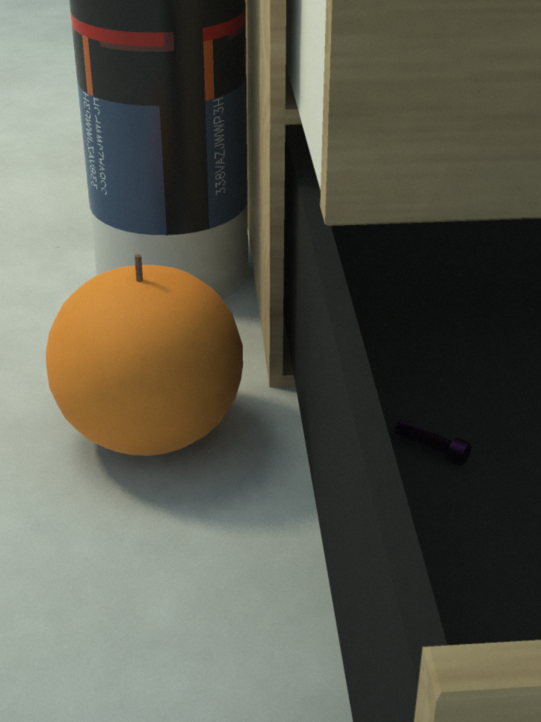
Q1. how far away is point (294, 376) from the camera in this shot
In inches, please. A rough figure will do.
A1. It's roughly 18 inches from the lens.

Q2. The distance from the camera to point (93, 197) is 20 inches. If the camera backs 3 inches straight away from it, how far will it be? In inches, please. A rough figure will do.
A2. That comes to 23 inches.

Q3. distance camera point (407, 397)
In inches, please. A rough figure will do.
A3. 18 inches.

